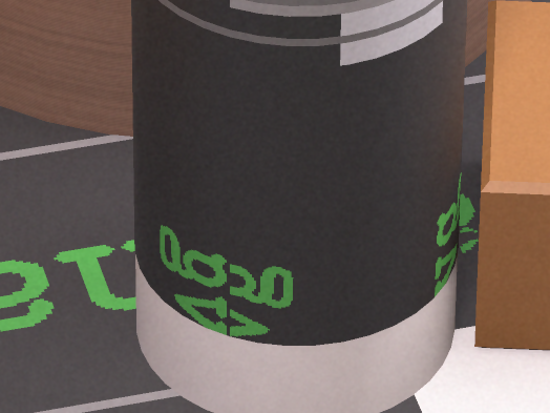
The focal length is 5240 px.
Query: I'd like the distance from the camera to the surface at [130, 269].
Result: I'd estimate 75.1 centimeters.
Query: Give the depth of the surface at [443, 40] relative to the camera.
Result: Roughly 69.5 centimeters from the viewpoint.
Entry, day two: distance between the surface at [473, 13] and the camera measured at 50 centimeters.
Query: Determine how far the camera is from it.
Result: The answer is 50 centimeters.
